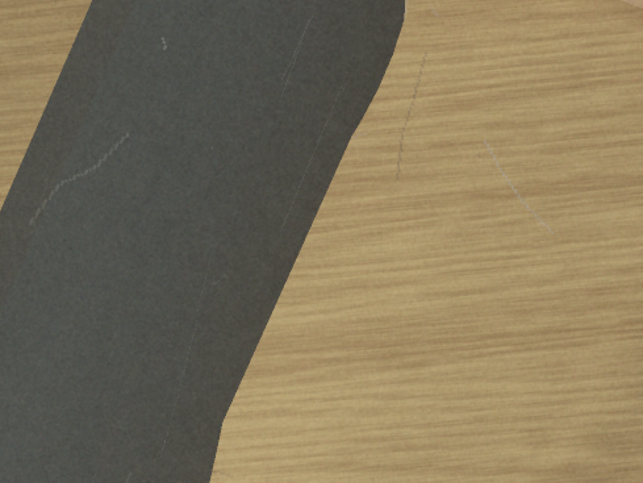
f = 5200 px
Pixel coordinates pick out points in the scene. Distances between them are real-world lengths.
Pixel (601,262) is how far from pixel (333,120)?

~16.1 centimetres.

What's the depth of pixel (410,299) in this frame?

~142.2 centimetres.

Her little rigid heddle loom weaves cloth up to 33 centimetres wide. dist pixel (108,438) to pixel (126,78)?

~14.3 centimetres.

